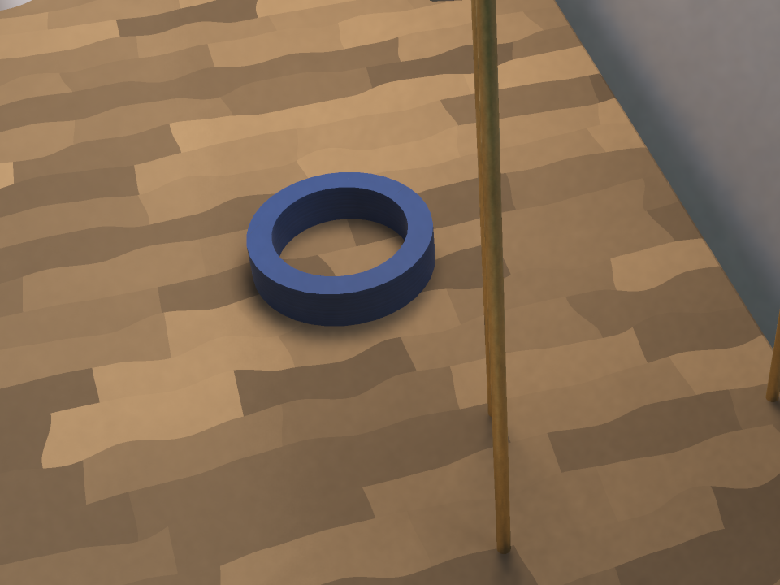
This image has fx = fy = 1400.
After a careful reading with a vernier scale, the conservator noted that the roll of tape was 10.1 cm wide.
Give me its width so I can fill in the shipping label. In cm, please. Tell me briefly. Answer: 10.1 cm, as you mentioned.
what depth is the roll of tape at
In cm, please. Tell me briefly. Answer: That's 74.1 cm.
